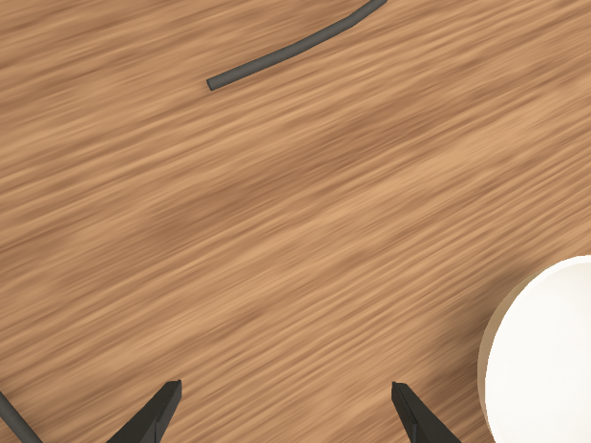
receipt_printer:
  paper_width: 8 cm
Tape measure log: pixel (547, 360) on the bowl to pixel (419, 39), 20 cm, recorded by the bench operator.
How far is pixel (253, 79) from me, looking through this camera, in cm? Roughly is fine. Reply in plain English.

The depth of pixel (253, 79) is 21 cm.

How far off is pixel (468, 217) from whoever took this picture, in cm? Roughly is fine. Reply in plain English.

The distance between the lens and pixel (468, 217) is 25 cm.

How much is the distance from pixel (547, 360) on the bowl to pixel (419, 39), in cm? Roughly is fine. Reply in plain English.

As the crow flies, pixel (547, 360) on the bowl to pixel (419, 39) is 20 cm.

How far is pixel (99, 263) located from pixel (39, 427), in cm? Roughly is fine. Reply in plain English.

In the real scene, pixel (99, 263) and pixel (39, 427) are separated by 7 cm, point to point.

